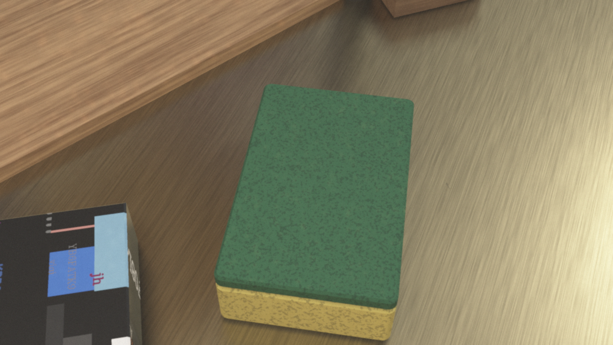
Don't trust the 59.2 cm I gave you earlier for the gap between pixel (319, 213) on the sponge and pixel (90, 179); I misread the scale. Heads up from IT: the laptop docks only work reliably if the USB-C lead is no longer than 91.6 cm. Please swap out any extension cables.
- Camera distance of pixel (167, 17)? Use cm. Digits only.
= 37.8
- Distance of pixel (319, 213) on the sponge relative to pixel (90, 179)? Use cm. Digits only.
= 11.2
